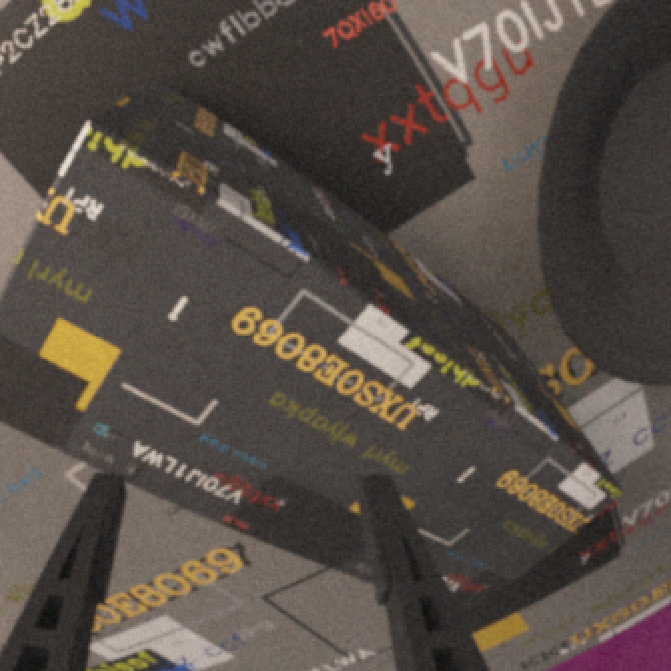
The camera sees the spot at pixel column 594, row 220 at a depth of 203 millimeters.
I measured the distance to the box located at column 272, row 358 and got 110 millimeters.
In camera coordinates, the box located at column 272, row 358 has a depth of 110 millimeters.
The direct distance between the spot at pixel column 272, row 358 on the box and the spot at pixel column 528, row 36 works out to 153 millimeters.
